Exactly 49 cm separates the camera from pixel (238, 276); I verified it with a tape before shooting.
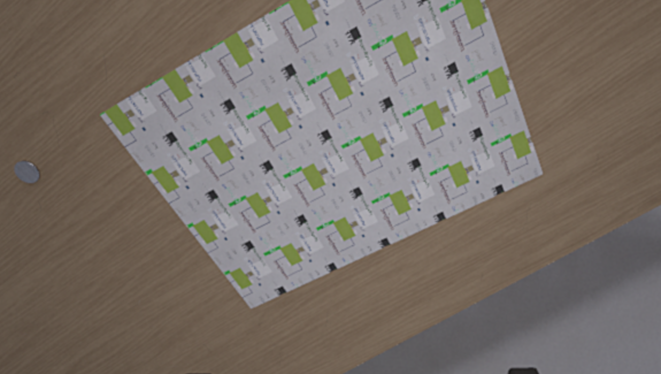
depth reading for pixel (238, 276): 49 cm
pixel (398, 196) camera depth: 44.4 cm
